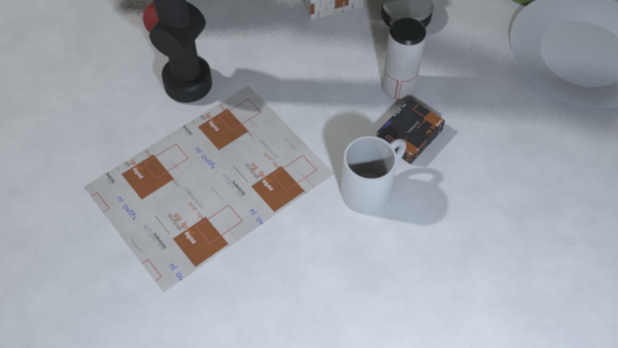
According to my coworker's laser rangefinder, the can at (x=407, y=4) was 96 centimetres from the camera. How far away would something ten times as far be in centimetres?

960 centimetres

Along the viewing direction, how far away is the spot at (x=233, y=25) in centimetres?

97.5 centimetres

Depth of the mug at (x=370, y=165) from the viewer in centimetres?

84.6 centimetres

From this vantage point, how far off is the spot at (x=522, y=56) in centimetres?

93.5 centimetres

